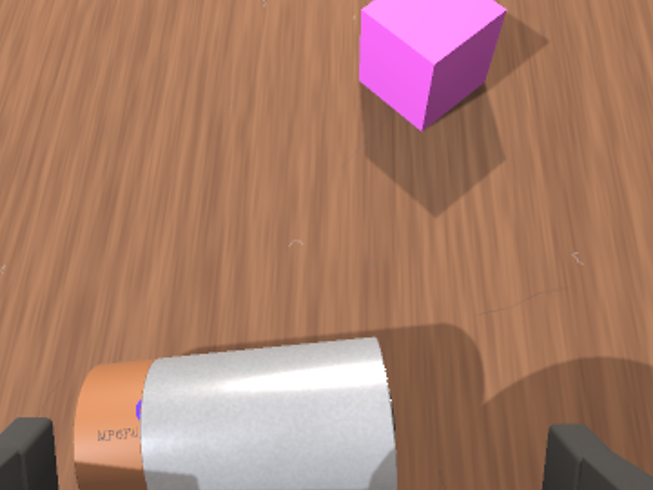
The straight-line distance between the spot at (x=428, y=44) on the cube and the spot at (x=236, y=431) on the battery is 109 mm.
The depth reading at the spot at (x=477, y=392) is 145 mm.
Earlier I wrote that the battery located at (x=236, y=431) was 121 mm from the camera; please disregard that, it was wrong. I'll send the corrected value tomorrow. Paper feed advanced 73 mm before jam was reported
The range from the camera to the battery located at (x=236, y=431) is 110 mm.
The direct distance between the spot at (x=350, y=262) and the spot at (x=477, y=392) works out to 46 mm.
